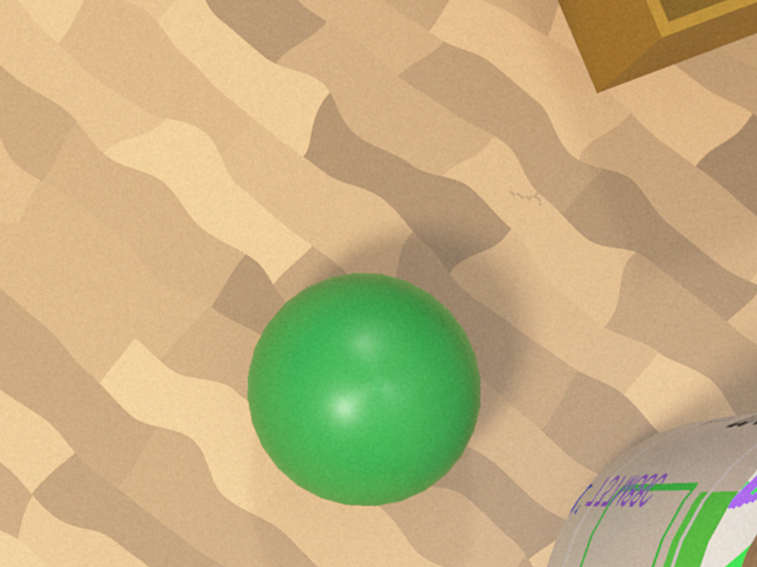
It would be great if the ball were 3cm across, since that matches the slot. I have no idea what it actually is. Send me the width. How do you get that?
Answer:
Depth ≈ 31.9 cm
Edge pixels: (248, 389), (480, 389)
Span in pixels = 480 - 248 = 232 px
Focal length ≈ 1910 px
Actual span = depth × span in pixels / focal length = 31.9 × 232 / 1910 = 3.9 cm
